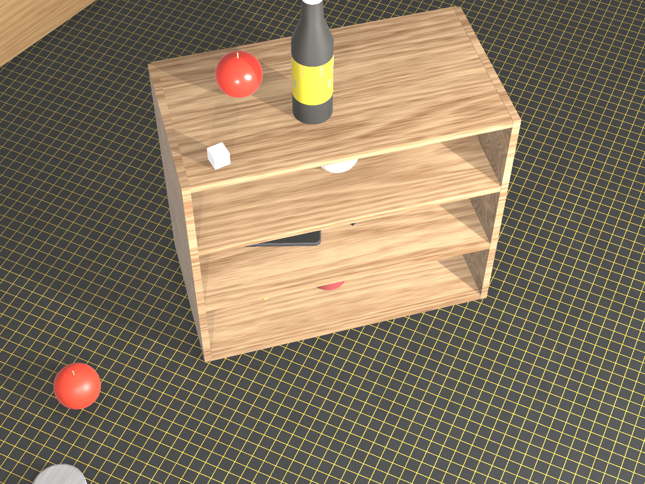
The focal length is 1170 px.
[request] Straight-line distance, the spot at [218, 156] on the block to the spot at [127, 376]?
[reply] 1.7ft
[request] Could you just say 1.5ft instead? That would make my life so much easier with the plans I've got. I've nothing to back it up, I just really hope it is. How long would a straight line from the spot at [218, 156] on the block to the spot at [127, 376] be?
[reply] 1.7ft
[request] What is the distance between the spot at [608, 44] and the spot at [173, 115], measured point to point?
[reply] 3.8ft
